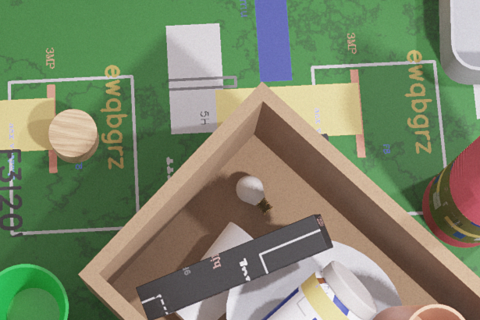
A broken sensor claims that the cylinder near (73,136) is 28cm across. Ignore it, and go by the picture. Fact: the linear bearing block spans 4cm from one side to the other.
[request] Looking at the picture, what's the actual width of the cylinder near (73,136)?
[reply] Something like 5cm.
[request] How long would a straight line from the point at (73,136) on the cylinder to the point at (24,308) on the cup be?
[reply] 19cm
